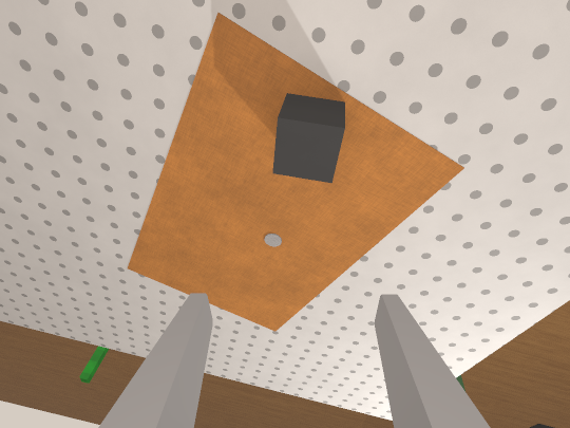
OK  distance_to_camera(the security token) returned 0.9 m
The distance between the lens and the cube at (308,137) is 0.248 m.
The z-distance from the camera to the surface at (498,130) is 0.275 m.
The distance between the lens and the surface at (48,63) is 0.294 m.
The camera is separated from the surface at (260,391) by 2.525 m.
